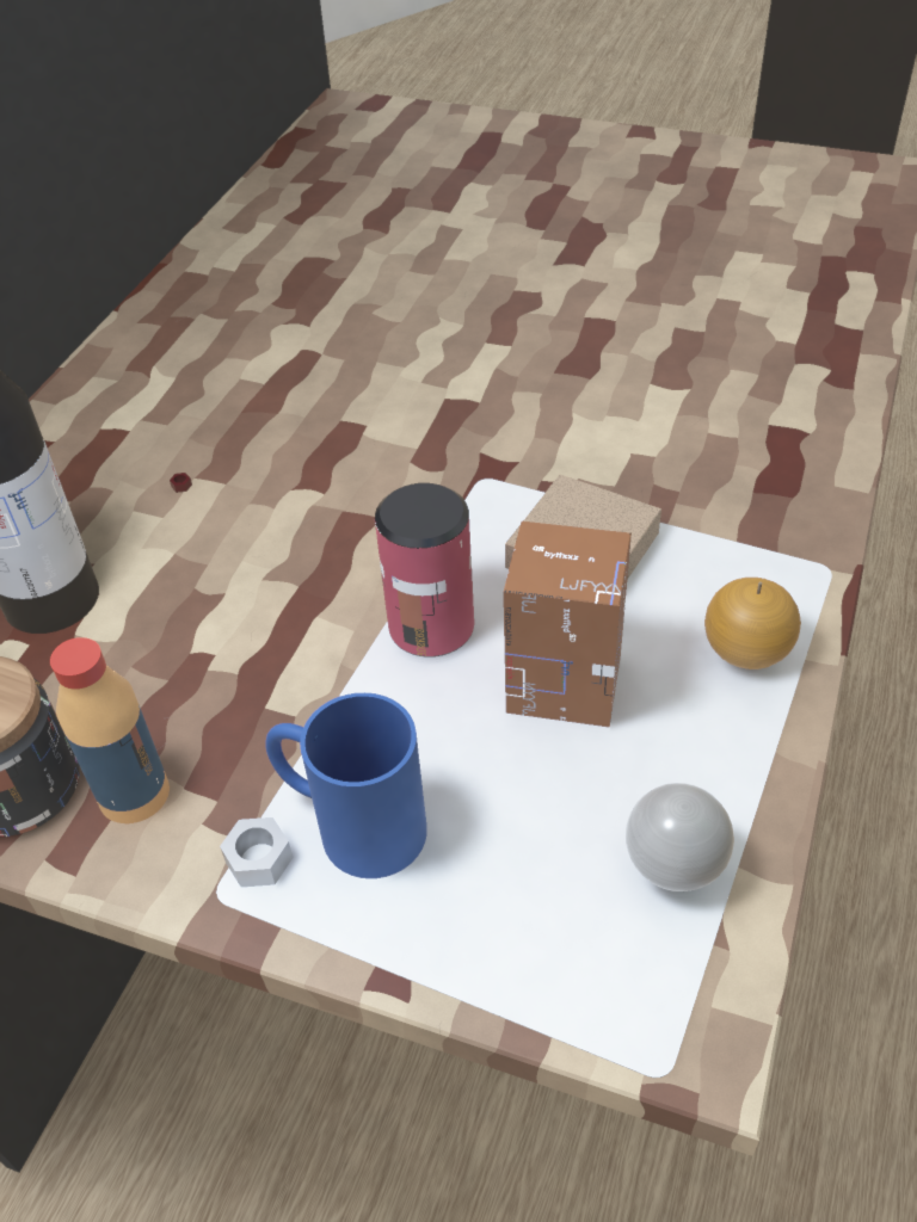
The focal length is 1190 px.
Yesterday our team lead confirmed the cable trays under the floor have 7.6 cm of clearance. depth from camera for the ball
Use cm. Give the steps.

Actual span ≈ 6.4 cm
Edges: (626, 837), (733, 837)
Span in pixels = 733 - 626 = 107 px
Depth = focal length * actual span / span in pixels = 1190 * 6.4 / 107 = 71.2 cm
